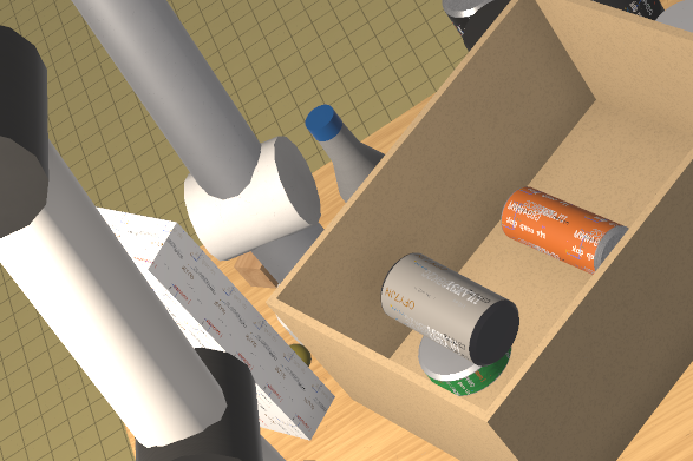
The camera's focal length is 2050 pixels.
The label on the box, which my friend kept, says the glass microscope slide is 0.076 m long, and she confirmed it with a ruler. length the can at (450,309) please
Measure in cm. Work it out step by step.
Distance ~ 188.4 cm
Opposite edges: (386, 276), (512, 342)
Size in the image = sqrt((512 - 386)**2 + (342 - 276)**2) = 142 px
Actual size = distance * size in the image / focal length = 188.4 * 142 / 2050 = 13.1 cm
